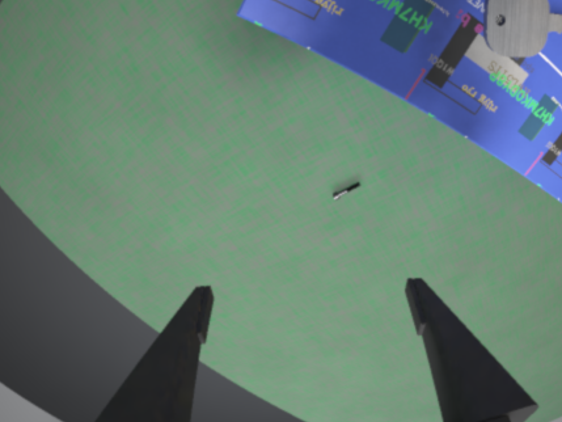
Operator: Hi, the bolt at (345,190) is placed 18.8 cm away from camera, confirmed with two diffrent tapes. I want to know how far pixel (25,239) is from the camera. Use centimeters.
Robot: 132.2 cm.
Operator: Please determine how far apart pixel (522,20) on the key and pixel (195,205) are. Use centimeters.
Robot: Straight line: 17.7 cm.
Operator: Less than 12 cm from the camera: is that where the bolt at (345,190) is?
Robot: No.
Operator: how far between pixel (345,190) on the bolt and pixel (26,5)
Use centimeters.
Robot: Straight line: 19.5 cm.
